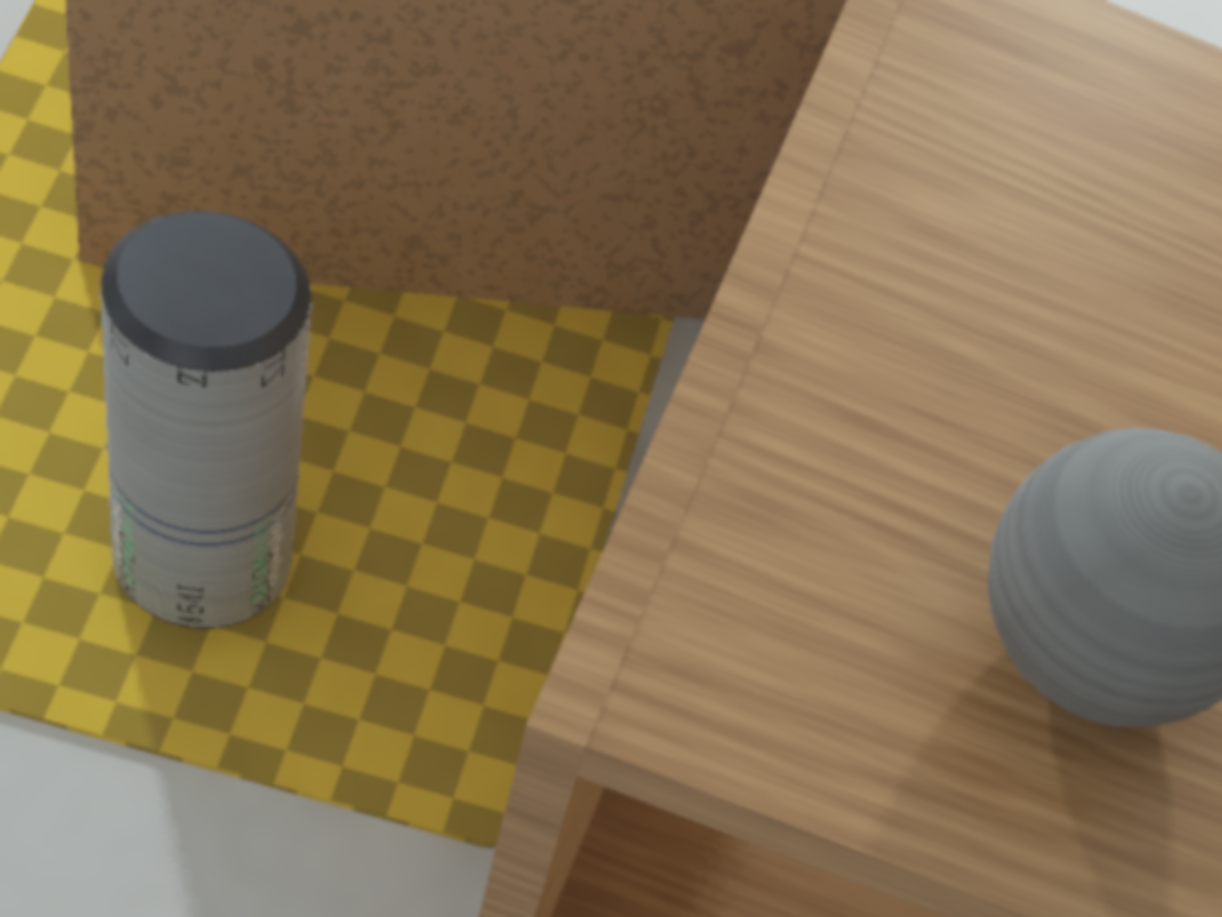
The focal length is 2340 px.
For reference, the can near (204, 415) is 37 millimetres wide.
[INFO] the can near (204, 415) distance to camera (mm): 446
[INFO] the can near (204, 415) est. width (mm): 37
